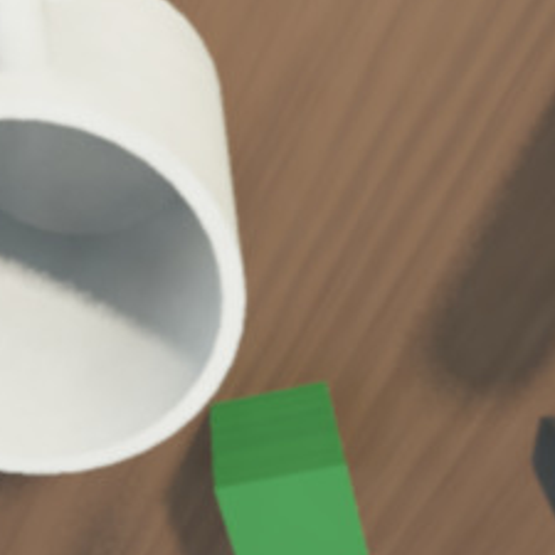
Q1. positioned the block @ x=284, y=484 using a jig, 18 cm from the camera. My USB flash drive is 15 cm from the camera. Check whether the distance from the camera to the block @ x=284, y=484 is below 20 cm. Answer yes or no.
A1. Yes.

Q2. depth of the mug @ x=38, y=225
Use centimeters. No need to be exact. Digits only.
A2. 17

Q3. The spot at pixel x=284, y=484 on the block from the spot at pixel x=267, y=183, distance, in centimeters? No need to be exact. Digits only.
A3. 6

